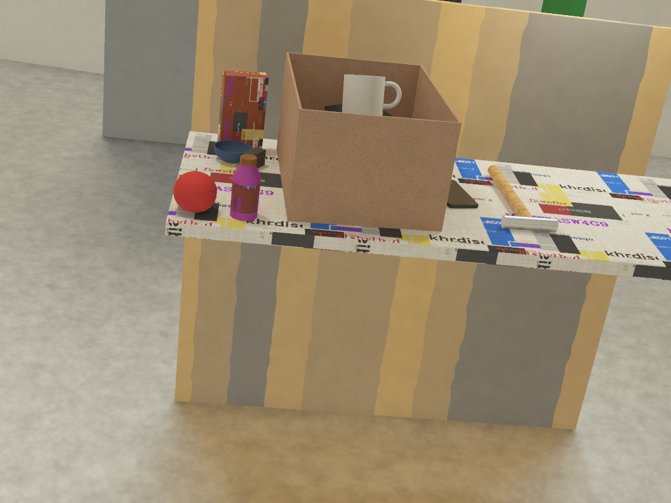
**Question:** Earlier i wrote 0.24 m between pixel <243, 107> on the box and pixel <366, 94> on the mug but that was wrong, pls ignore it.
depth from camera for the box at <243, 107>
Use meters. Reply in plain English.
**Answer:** It's roughly 2.11 m from the lens.

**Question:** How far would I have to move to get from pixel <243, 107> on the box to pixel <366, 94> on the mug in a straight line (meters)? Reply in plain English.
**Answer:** ~0.29 m

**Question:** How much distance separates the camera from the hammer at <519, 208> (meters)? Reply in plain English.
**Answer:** Its depth is about 2 m.

